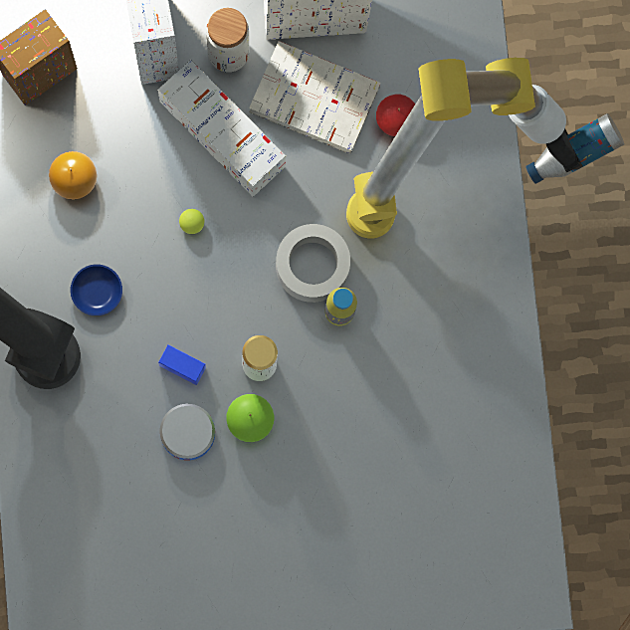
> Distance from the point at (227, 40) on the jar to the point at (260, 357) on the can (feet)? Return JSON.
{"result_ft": 1.6}
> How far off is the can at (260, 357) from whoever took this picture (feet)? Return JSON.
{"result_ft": 10.4}
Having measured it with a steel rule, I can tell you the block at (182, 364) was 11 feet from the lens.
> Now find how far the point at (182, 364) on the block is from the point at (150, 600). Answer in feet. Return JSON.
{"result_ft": 1.2}
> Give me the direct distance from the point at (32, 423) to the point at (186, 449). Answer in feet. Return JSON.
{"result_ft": 0.8}
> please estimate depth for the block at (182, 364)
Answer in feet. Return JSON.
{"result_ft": 11}
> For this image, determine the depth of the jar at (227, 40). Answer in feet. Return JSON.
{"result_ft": 10.9}
